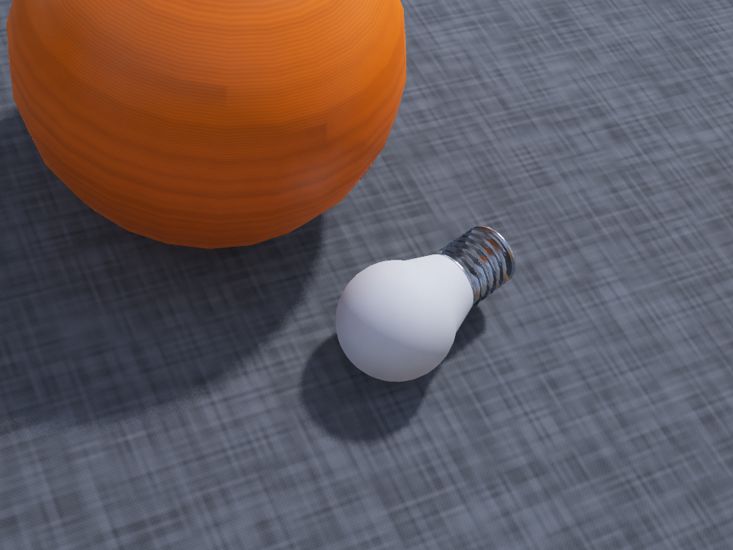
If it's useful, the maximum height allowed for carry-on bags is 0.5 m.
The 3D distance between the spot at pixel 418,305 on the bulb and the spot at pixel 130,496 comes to 0.06 m.
